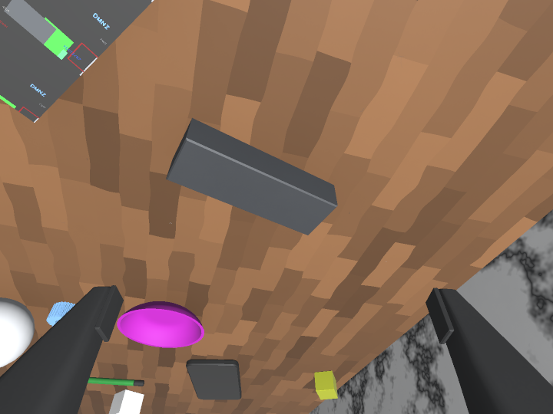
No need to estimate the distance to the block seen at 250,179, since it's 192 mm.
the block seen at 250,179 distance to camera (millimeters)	192
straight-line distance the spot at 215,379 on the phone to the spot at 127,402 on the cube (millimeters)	141
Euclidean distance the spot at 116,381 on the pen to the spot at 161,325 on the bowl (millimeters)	177
